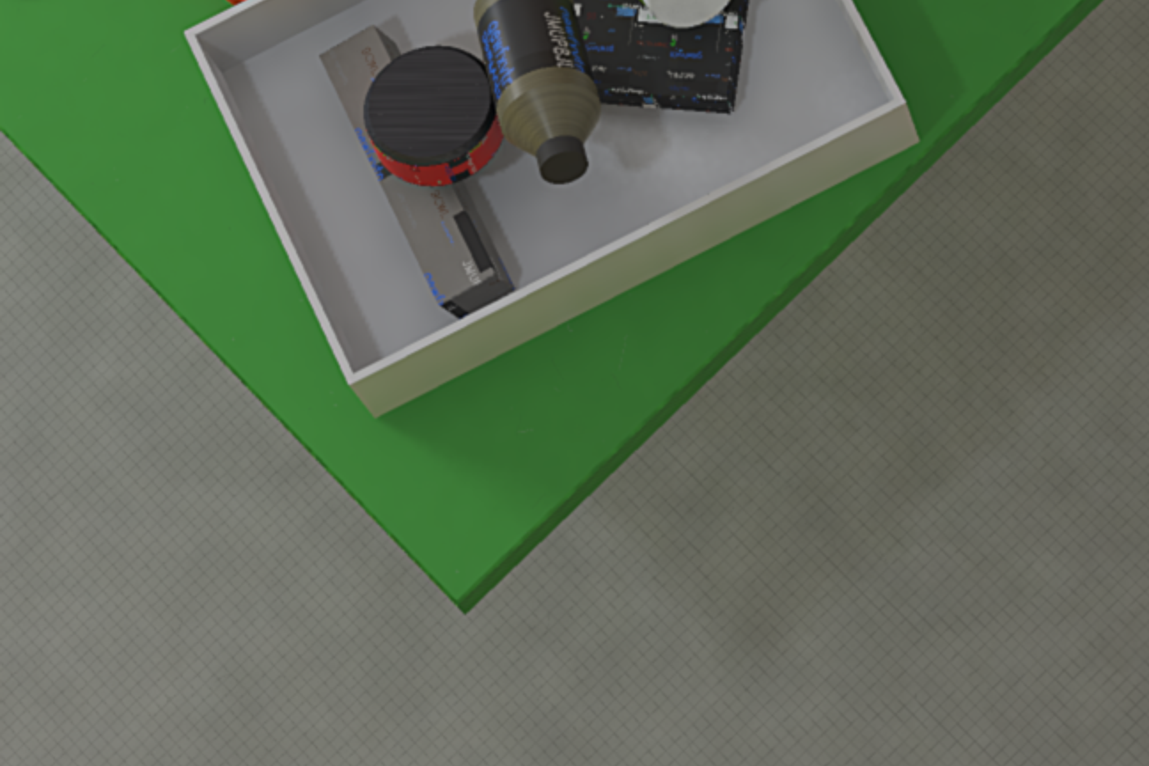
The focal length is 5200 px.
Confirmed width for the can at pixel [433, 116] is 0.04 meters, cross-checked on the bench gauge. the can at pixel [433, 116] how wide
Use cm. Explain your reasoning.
True span ~ 4.0 cm, as given
Answer: 4.0 cm
